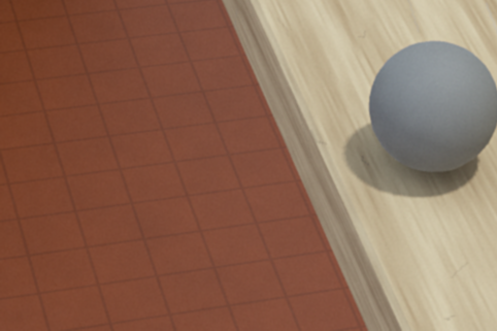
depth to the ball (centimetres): 72.2
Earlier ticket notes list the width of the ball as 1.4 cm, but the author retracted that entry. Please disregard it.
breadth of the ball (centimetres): 4.2
